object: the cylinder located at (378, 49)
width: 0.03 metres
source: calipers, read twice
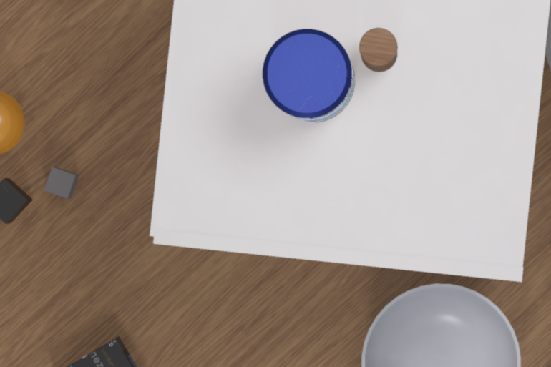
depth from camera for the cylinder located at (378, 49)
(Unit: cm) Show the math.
Physical size ≈ 3.0 cm (given)
Opposite edges: (359, 50), (397, 50)
Size in the image = 397 - 359 = 38 px
Focal length ≈ 2080 px
Depth = focal length * physical size / size in the image = 2080 * 3.0 / 38 = 164.2 cm
